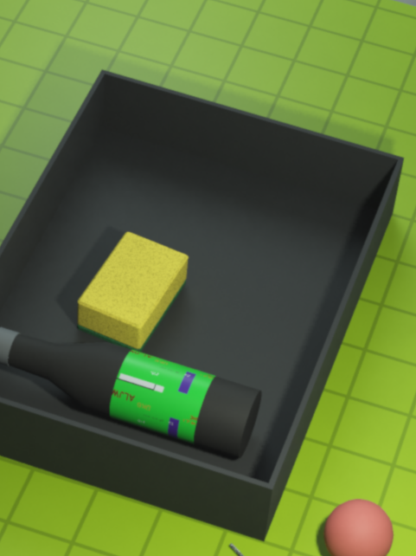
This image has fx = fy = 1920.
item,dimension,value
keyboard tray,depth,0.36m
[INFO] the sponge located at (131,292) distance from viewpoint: 1.7m.
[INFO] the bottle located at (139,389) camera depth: 1.61m.
